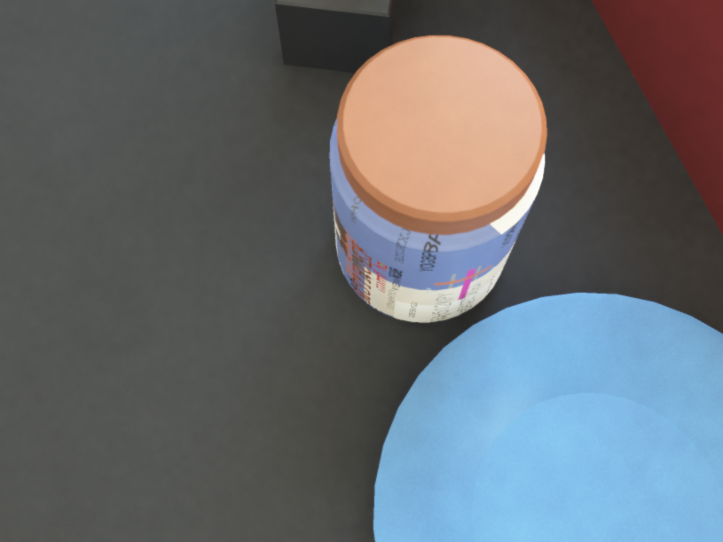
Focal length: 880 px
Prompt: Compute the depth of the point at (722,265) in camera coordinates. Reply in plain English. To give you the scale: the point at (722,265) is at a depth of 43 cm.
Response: The camera is 43 cm from the point at (722,265).

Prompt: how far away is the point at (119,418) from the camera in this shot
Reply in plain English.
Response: Depth: 40.5 cm.

